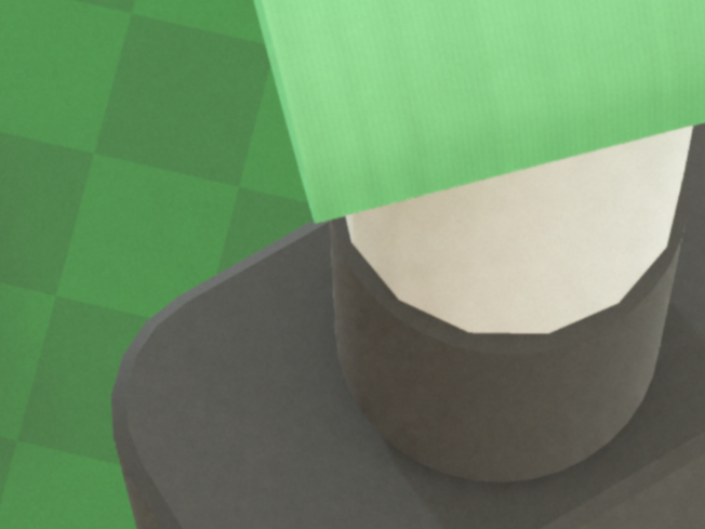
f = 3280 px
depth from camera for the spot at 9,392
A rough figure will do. Around 66 cm.
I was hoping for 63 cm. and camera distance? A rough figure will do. It's about 66 cm away.
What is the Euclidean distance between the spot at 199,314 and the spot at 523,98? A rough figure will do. About 14 cm apart.
